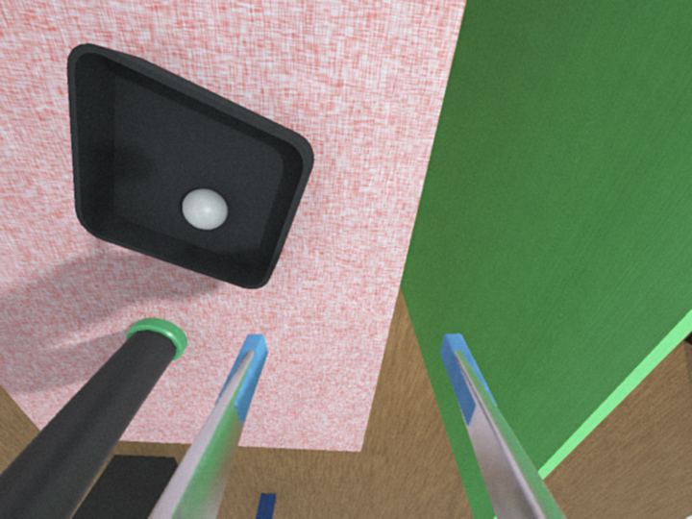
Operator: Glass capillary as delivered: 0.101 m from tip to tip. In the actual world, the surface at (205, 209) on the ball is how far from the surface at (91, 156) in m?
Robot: 0.126 m
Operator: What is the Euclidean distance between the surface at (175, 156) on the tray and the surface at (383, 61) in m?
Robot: 0.257 m
